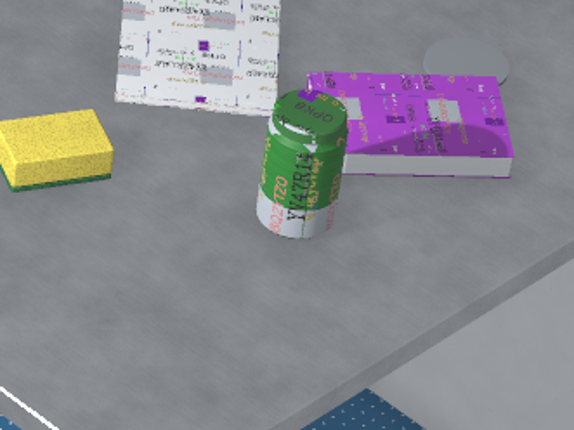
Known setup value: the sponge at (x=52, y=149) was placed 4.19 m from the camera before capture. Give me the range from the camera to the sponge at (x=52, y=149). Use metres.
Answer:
4.19 m
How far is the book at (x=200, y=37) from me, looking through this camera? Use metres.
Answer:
4.39 m
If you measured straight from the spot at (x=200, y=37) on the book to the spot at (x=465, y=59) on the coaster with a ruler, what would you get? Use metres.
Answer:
0.25 m
